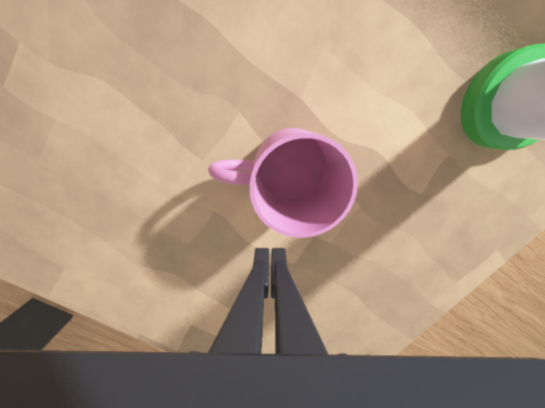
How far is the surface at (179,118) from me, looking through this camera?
23.1 centimetres
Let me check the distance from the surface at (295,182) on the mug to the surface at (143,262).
20.5 centimetres
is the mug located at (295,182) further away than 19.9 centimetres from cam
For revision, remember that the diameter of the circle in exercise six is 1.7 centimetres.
Yes
